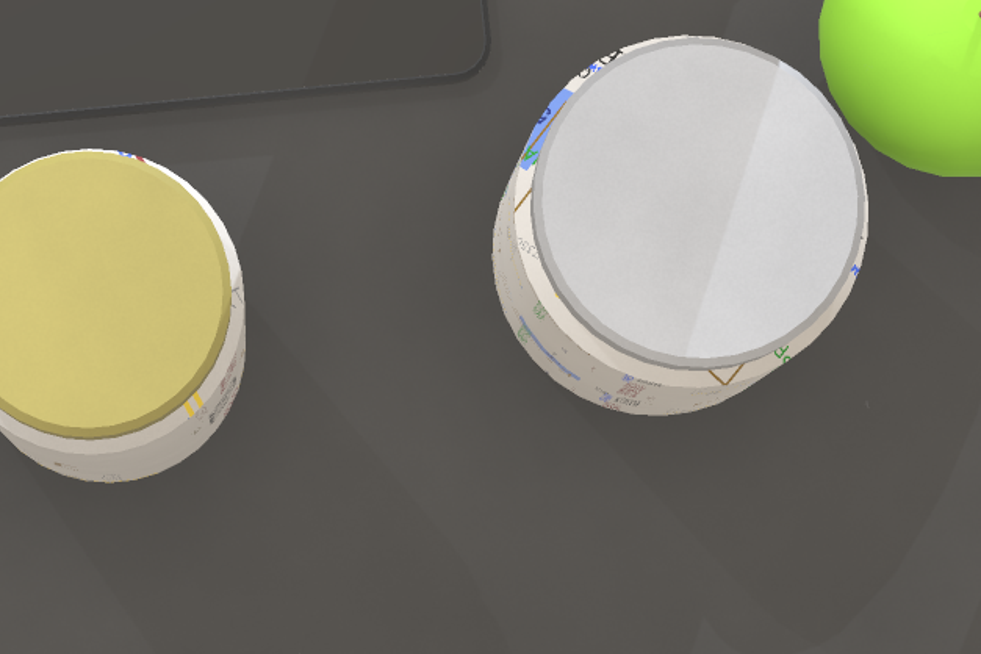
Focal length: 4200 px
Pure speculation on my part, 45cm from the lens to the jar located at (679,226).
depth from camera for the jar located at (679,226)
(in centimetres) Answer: 100 centimeters
